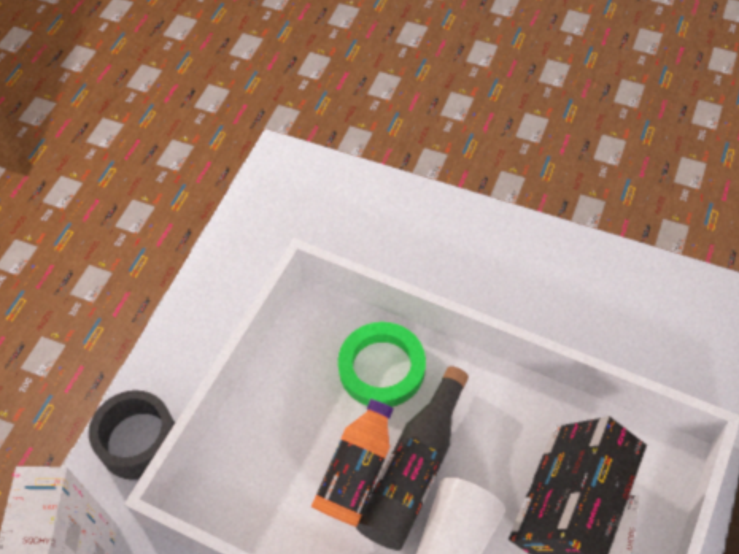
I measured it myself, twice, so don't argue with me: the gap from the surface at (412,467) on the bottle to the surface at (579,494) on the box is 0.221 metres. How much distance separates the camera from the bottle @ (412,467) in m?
1.222
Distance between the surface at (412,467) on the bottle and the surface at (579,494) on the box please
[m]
0.221
